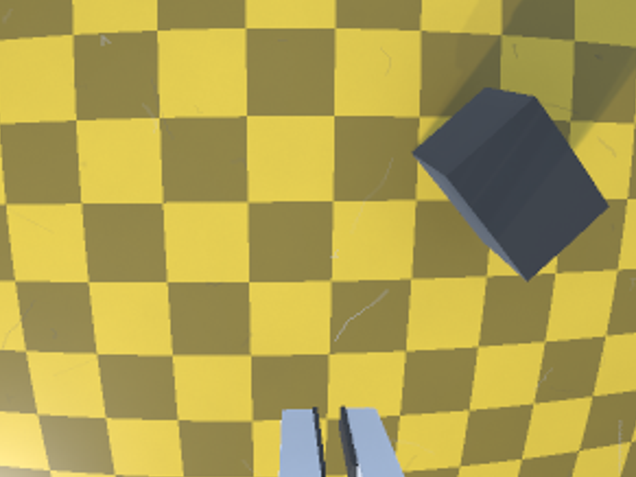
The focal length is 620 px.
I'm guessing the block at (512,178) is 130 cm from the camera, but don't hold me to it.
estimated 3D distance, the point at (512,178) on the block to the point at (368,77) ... 4.5 cm.
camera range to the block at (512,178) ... 13 cm.
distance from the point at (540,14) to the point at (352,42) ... 5.2 cm.
